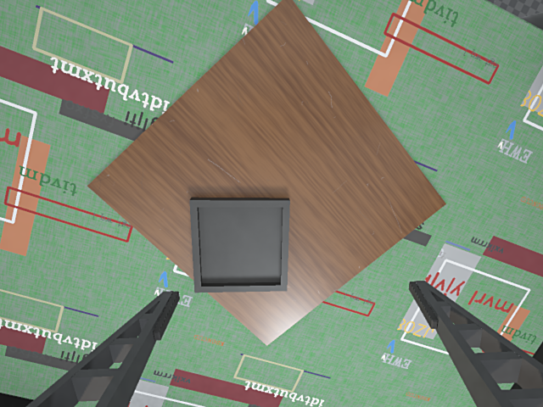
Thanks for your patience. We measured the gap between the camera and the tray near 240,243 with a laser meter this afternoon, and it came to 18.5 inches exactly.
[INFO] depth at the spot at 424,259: 19.4 inches
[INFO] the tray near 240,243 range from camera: 18.5 inches
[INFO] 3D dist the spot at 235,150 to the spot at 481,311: 16.7 inches
